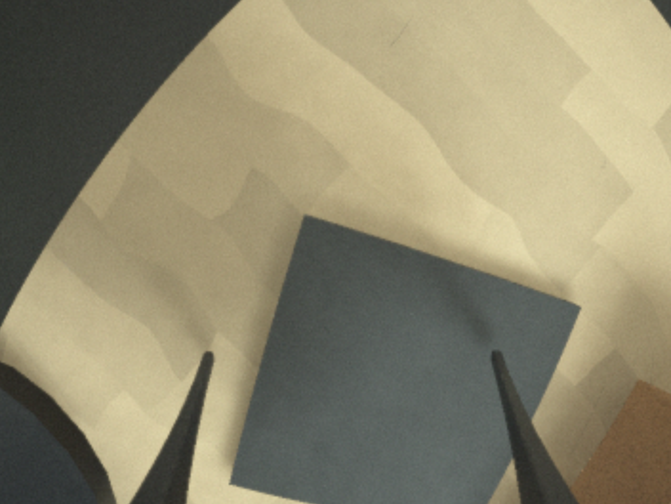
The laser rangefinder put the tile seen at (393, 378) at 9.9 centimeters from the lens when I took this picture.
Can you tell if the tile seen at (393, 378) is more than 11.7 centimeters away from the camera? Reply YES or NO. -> NO
